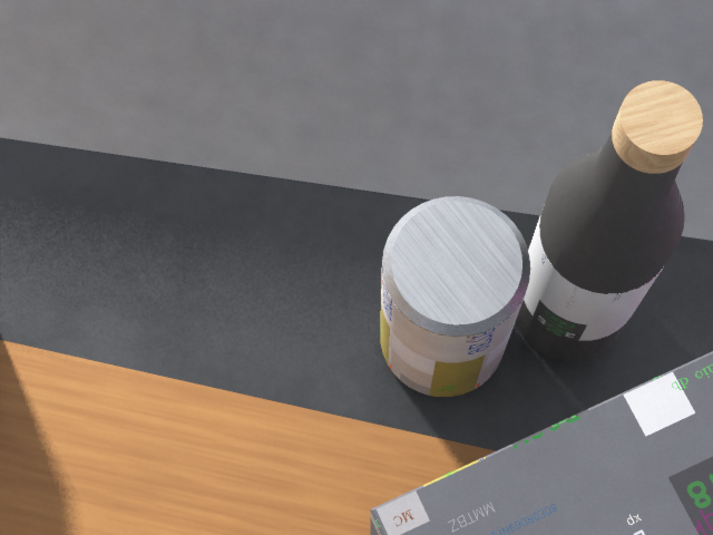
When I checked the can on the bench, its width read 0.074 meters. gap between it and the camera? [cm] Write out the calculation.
Actual span = 7.4 cm (from the question)
Edges: (381, 294), (522, 298)
Span in pixels = sqrt((522 - 381)^2 + (298 - 294)^2) = 141 px
Focal length ≈ 1270 px
Depth = focal length * actual span / span in pixels = 1270 * 7.4 / 141 = 66.7 cm
